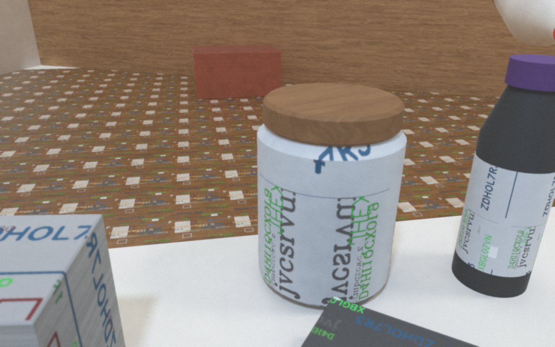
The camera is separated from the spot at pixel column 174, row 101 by 3127 mm.
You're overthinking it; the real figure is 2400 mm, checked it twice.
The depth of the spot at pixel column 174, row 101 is 2400 mm.
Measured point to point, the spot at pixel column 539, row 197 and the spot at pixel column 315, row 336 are 107 mm apart.
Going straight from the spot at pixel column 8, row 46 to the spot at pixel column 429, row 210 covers 3054 mm.
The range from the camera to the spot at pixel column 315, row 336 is 147 mm.
